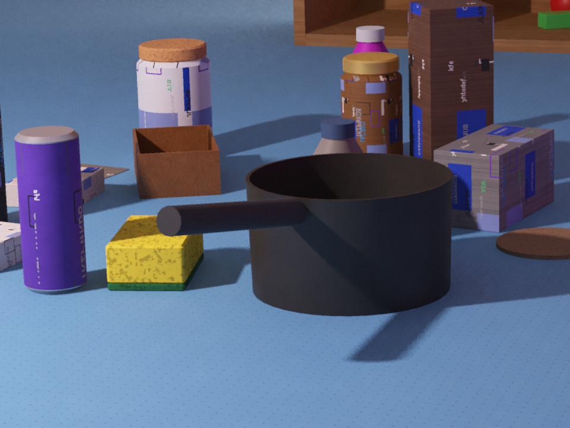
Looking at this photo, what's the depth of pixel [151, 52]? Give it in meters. roughly 2.01 metres
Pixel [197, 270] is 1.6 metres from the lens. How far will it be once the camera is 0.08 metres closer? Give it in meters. 1.52 metres
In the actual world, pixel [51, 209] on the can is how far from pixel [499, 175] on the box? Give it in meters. roughly 0.41 metres
